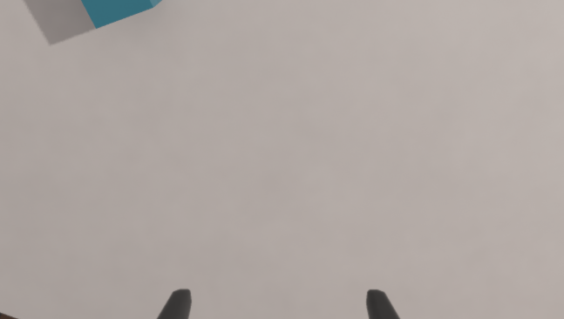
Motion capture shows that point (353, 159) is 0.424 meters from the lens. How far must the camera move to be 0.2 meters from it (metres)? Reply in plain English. That comes to 0.224 meters.
